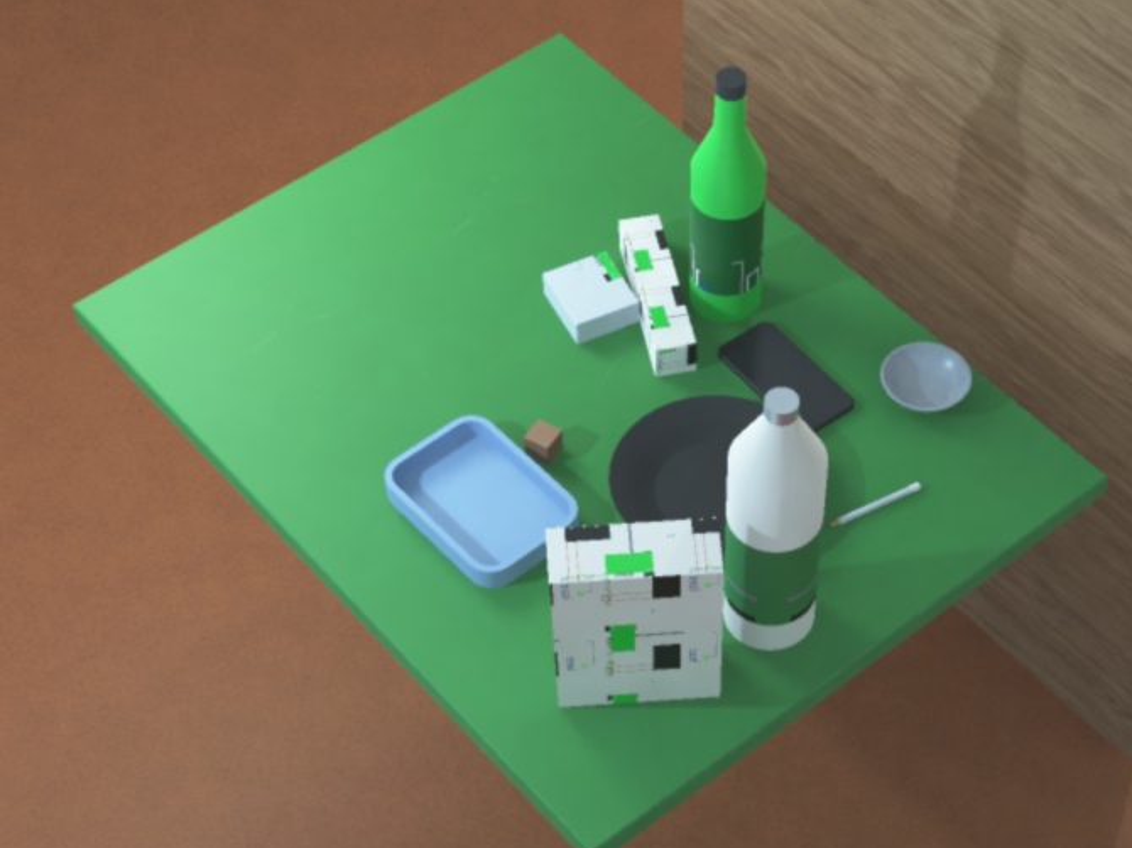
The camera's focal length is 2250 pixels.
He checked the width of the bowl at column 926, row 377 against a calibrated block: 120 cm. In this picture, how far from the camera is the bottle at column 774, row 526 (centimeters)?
About 199 cm from the camera.
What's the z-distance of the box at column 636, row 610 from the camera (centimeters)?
Somewhere near 199 cm.
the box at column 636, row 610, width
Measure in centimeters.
Around 15 cm across.
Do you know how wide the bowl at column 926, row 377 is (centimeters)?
Roughly 9 cm. The 120 cm figure must have the wrong number or unit.
